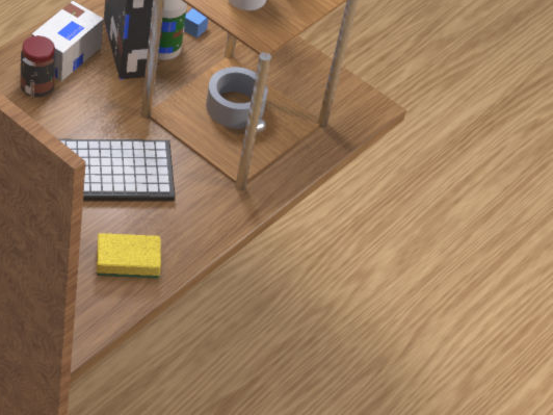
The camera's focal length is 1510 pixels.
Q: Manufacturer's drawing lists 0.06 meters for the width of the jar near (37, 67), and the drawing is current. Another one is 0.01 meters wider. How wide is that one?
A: 0.07 meters
